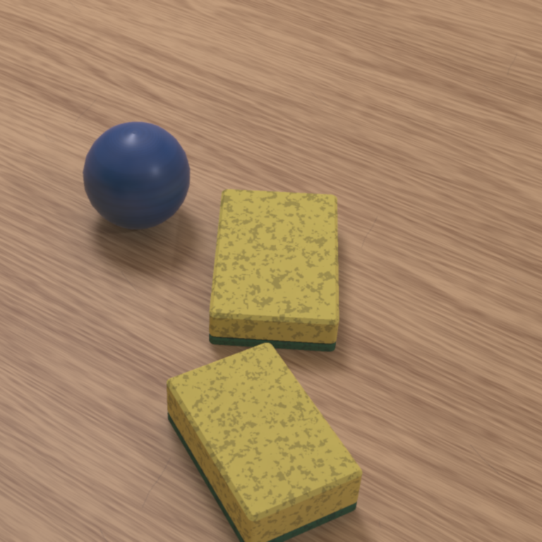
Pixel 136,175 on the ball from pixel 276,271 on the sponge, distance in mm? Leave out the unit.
101

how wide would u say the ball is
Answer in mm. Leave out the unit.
65

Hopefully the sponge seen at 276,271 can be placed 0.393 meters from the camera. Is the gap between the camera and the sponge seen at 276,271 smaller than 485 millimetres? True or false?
false

